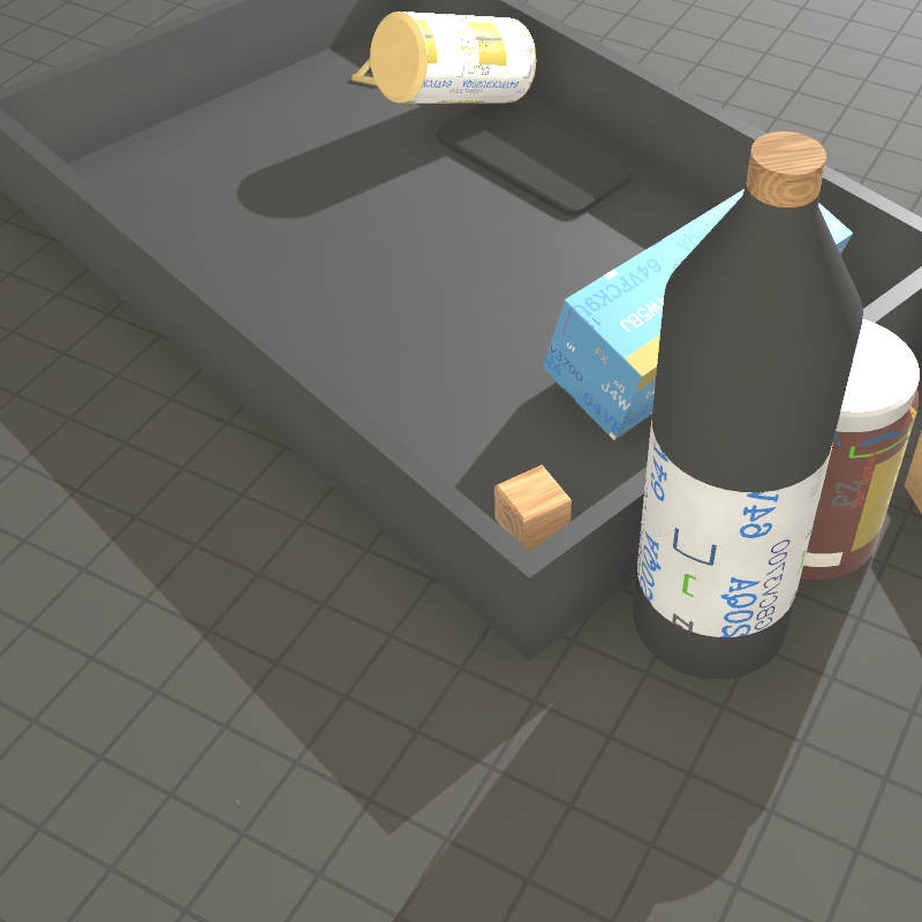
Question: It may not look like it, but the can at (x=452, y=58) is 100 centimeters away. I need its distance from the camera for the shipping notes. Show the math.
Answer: Distance ≈ 100.0 cm (as stated)
Answer: 100.0 cm
